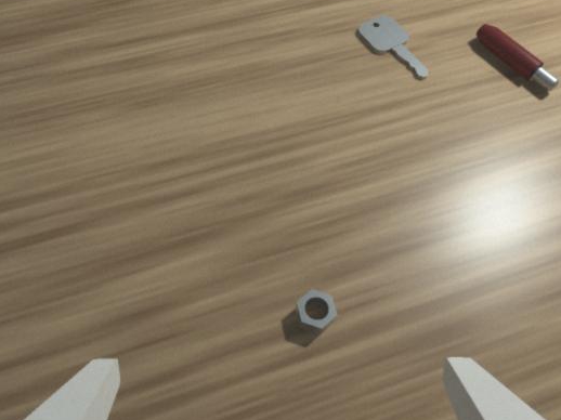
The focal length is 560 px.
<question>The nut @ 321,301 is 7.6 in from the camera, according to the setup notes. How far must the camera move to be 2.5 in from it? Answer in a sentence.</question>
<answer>Going by the figure you gave, it's 5.1 in.</answer>
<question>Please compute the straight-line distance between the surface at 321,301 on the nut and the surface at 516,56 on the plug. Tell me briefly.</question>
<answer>Straight line: 5.8 in.</answer>
